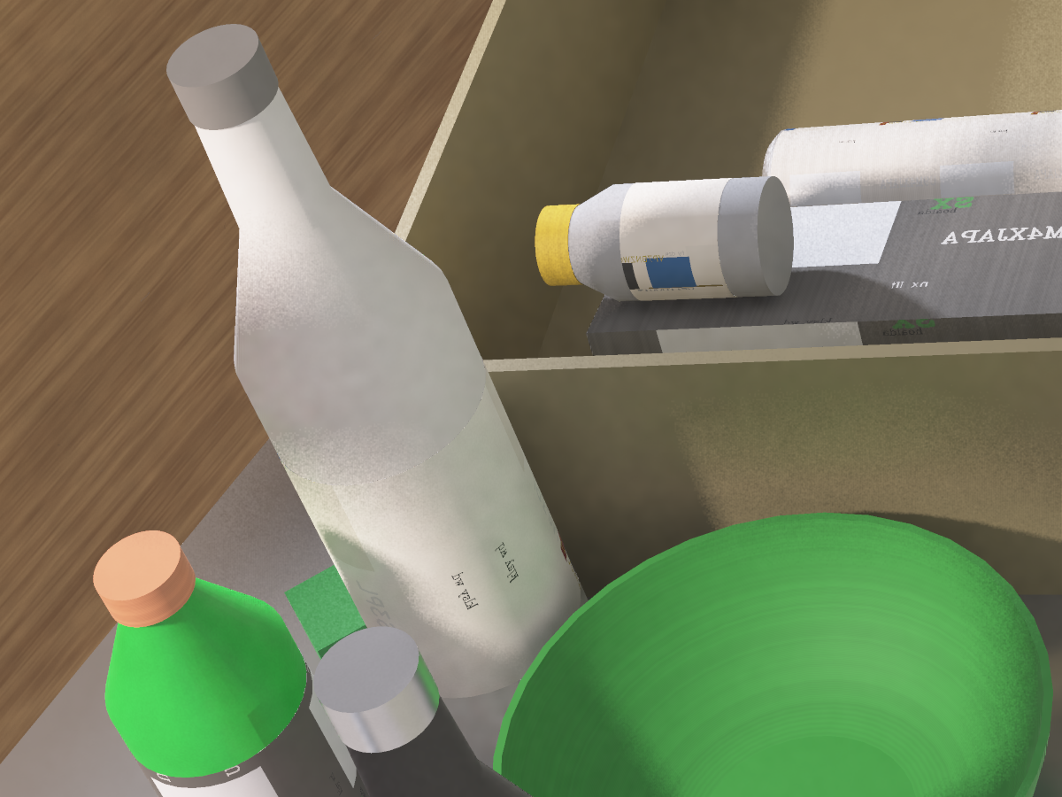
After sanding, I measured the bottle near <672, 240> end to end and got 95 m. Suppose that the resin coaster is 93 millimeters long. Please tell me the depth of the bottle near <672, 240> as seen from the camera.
approximately 1068 millimeters
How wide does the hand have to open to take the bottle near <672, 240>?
approximately 43 millimeters
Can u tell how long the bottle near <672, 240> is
It looks closer to 95 millimeters, so I'd double-check that 95 m.
